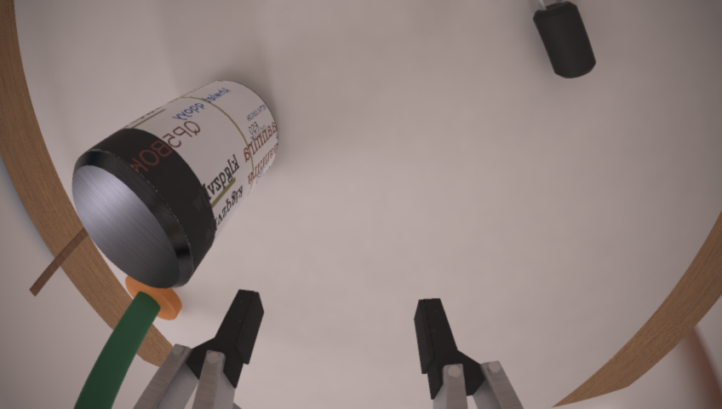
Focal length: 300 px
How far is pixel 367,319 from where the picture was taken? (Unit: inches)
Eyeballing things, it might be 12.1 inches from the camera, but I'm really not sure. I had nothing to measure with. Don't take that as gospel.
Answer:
~11.3 inches
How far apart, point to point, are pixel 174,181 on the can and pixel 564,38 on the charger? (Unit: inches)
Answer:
~7.3 inches
